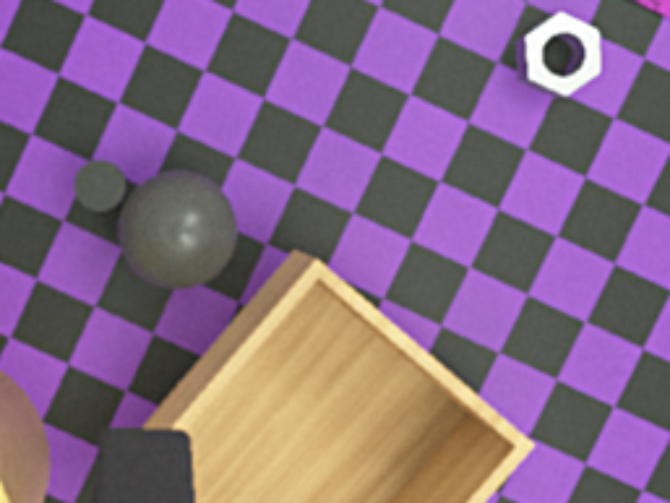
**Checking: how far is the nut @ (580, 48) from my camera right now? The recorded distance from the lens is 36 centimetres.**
36 centimetres

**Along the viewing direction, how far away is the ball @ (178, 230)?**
31.6 centimetres

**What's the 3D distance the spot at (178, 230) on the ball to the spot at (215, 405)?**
6.4 centimetres

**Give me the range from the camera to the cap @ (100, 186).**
32.7 centimetres

